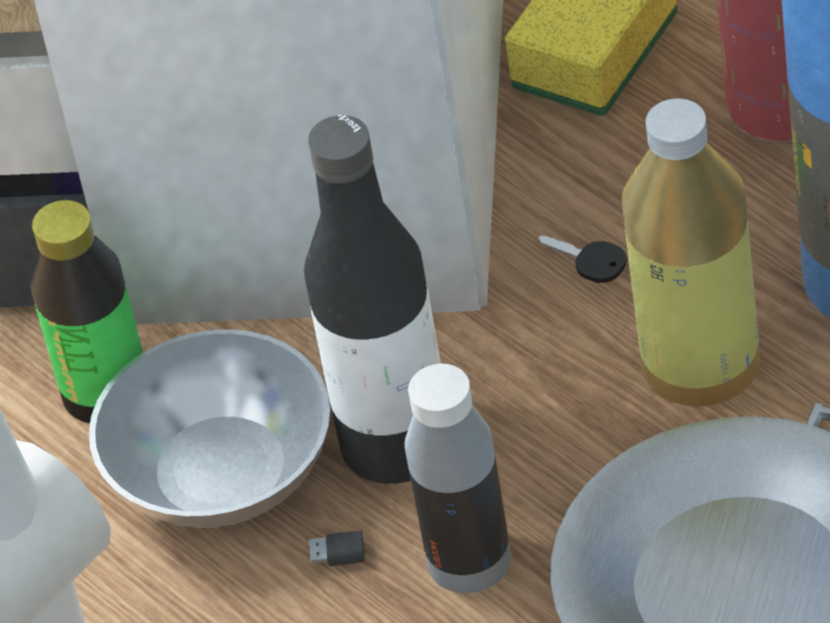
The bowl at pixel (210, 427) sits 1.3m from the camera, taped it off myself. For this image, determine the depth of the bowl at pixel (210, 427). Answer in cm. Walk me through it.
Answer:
Distance from the camera ~ 130.0 cm (given)
Answer: 130.0 cm
